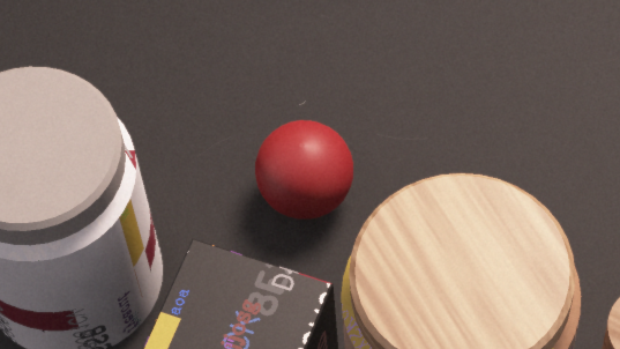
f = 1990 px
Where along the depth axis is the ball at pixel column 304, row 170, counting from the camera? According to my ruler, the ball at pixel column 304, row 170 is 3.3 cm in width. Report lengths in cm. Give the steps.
Physical size: about 3.3 cm (given)
Edge pixels: (255, 169), (352, 169)
Apparent size = 352 - 255 = 97 px
Distance from the camera = focal length * physical size / apparent size = 1990 * 3.3 / 97 = 67.7 cm
